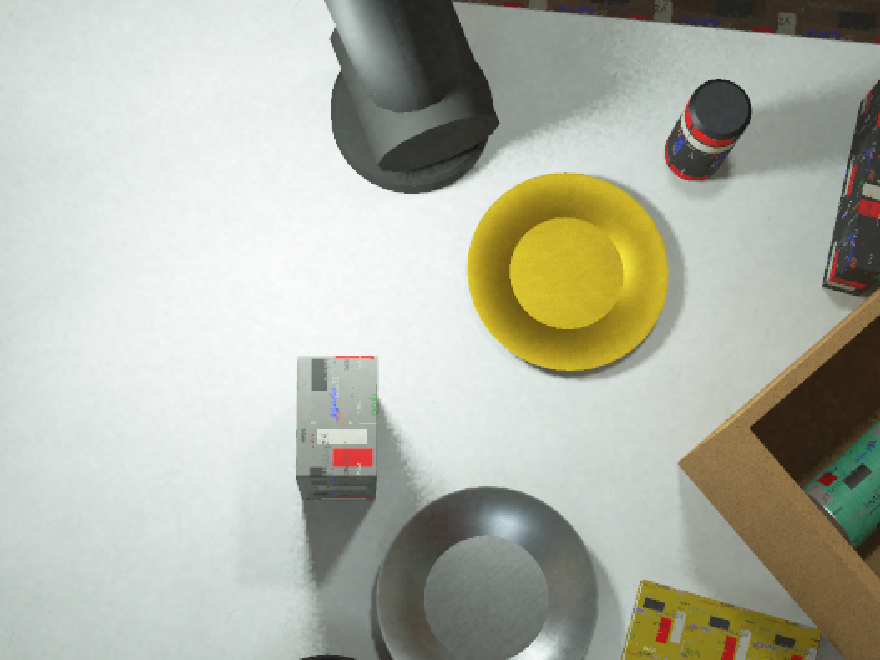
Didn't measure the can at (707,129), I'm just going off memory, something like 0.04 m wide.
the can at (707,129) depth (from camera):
1.49 m
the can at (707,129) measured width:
0.05 m
